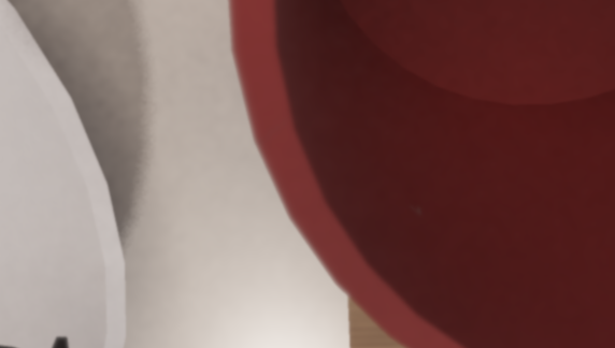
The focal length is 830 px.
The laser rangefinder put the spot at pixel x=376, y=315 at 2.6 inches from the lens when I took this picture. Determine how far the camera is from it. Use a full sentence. The camera is separated from the spot at pixel x=376, y=315 by 2.6 inches.
